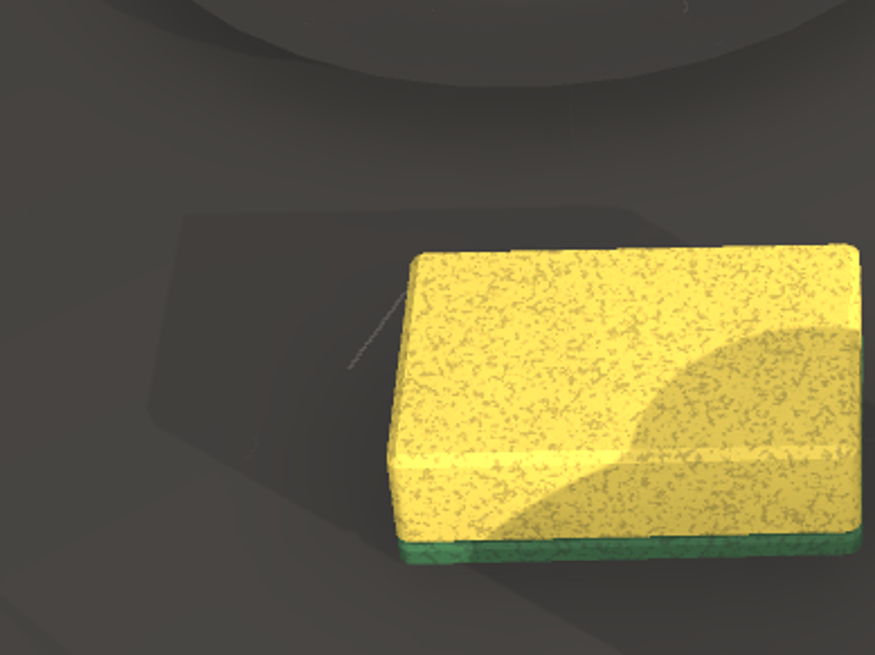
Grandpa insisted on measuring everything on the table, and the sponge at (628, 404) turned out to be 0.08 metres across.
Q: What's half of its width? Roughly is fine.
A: 0.04 metres
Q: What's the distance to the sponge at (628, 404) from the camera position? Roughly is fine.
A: about 1.04 metres
